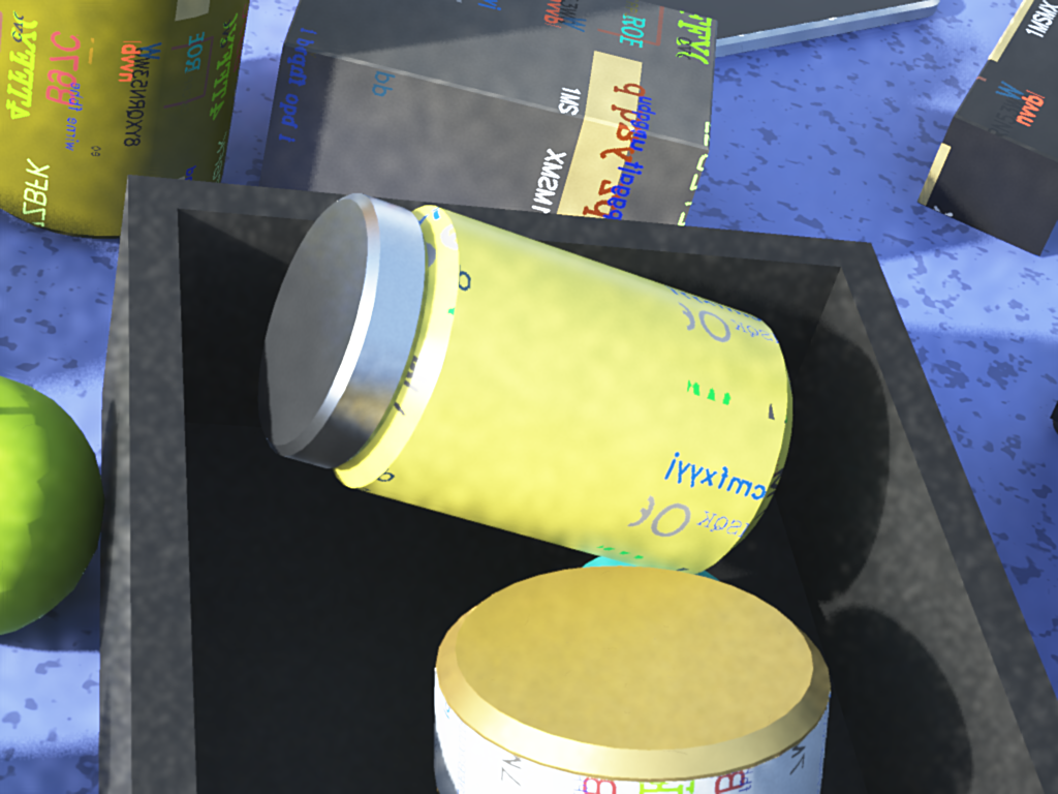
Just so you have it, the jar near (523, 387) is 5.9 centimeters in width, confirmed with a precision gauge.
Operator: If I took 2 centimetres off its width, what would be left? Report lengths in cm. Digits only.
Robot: 3.9
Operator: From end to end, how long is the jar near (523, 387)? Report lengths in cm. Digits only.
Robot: 11.3
